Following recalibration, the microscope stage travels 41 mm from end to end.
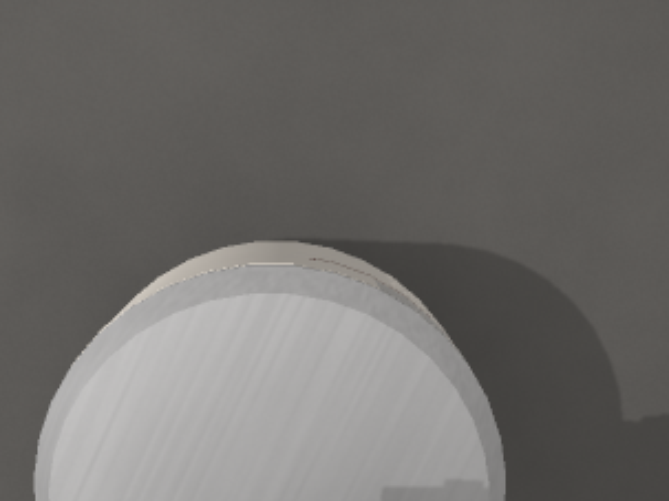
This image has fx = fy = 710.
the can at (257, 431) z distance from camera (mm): 122
